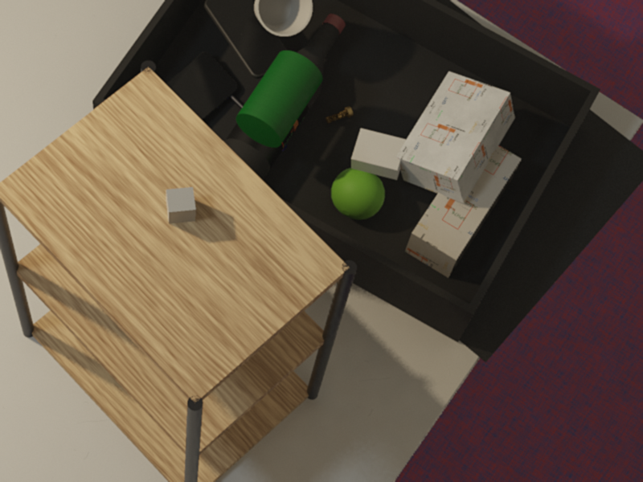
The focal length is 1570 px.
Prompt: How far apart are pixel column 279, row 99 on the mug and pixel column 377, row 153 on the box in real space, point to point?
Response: 0.17 meters.

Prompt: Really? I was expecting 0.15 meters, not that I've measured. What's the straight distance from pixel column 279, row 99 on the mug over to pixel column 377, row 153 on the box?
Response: 0.17 meters.

